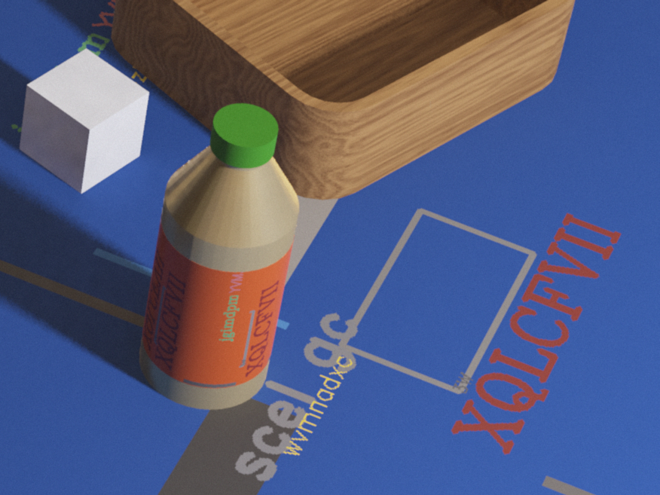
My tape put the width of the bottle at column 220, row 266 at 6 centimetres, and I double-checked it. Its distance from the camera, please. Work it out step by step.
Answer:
True size ≈ 6.0 cm (from the question)
Opposite edges: (156, 244), (287, 268)
Apparent size = √((287 − 156)² + (268 − 244)²) = 133 px
Focal length ≈ 3350 px
Depth = focal length × true size / apparent size = 3350 × 6.0 / 133 = 151.1 cm
